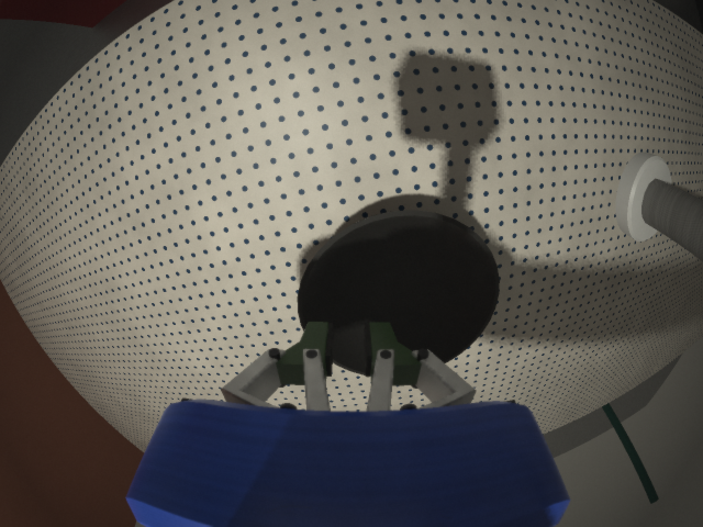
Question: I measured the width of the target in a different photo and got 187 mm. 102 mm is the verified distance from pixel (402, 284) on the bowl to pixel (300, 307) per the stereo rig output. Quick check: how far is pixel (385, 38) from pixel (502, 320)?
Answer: 311 mm

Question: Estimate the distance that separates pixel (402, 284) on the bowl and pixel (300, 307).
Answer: 102 mm

